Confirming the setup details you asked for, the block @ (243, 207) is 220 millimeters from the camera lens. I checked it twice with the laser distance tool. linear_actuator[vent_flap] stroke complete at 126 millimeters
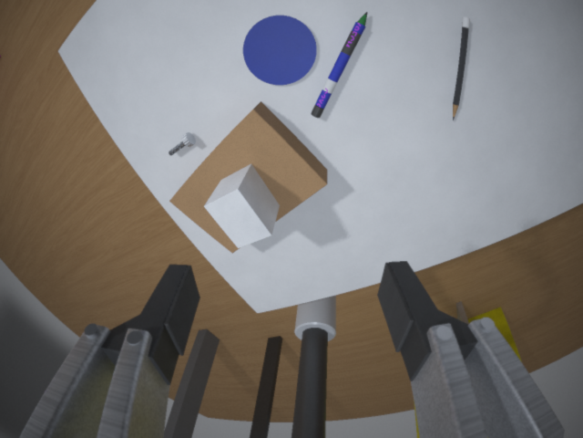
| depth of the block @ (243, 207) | 220 millimeters |
